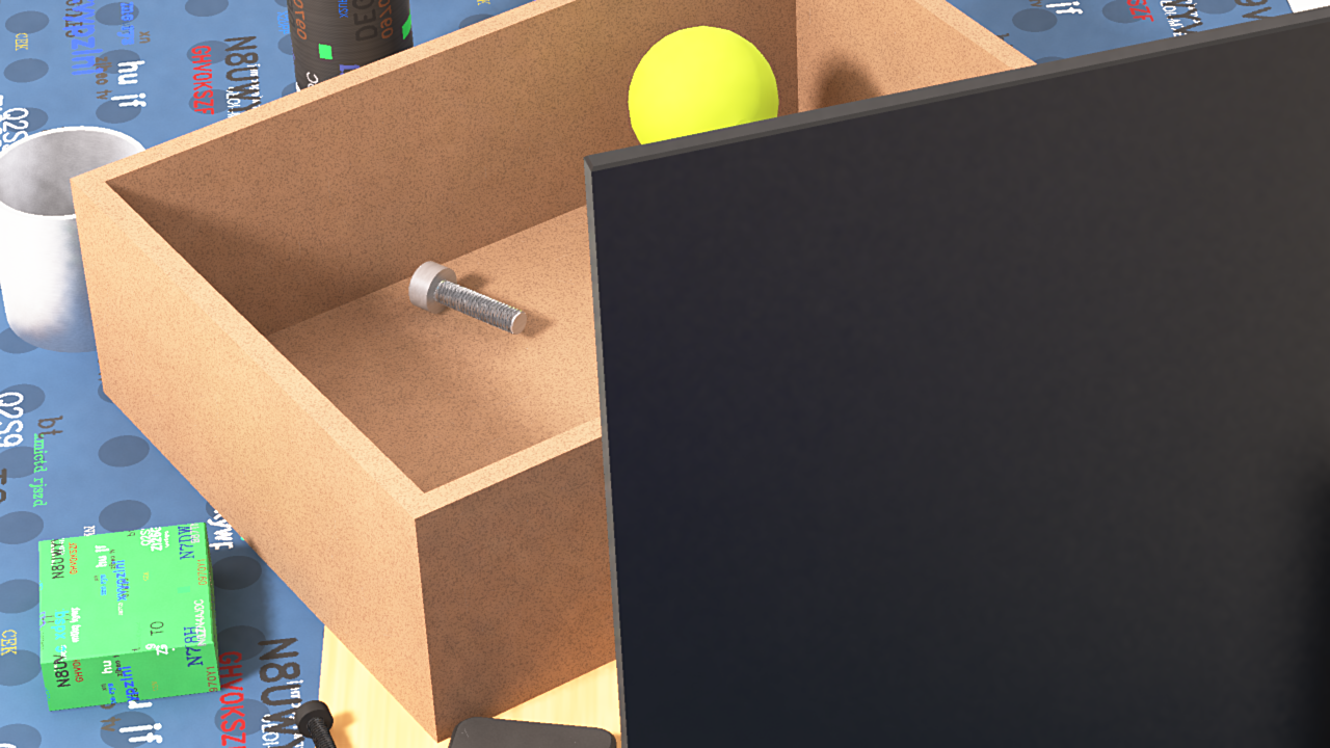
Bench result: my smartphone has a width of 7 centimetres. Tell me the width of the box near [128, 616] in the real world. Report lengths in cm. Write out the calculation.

Distance ~ 167.0 cm
Edges: (40, 626), (214, 606)
Size in the image = sqrt((214 - 40)**2 + (626 - 606)**2) = 175 px
Focal length ~ 3960 px
Actual size = distance * size in the image / focal length = 167.0 * 175 / 3960 = 7.4 cm
